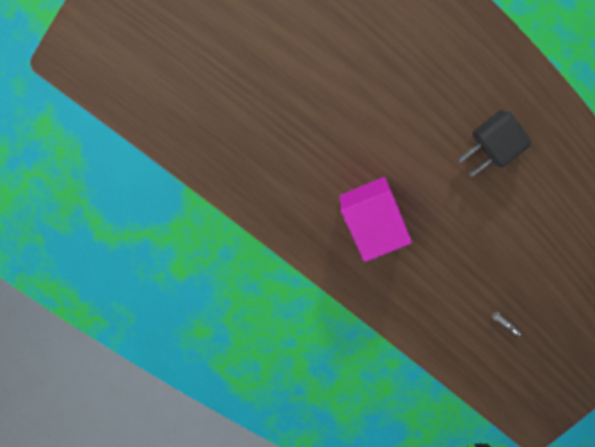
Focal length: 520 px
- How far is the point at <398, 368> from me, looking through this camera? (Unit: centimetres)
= 39.4
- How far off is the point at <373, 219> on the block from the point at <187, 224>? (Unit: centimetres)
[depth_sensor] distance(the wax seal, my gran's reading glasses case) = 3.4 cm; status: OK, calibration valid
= 13.5
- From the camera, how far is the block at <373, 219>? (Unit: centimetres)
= 31.8
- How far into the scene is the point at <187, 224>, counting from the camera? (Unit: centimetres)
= 36.7
